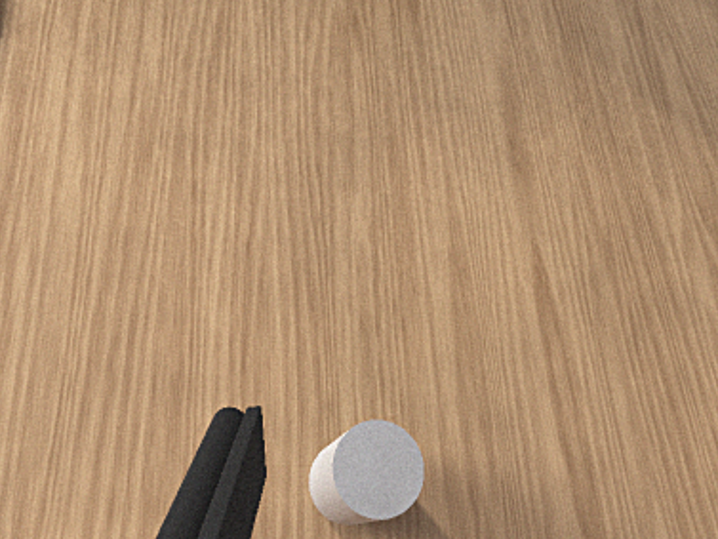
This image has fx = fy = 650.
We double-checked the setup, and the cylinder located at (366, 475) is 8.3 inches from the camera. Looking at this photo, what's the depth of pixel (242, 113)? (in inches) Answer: Roughly 12 inches
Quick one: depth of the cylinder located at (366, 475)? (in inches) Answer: 8.3 inches
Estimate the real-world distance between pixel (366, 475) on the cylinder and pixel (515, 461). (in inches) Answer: Roughly 3.5 inches
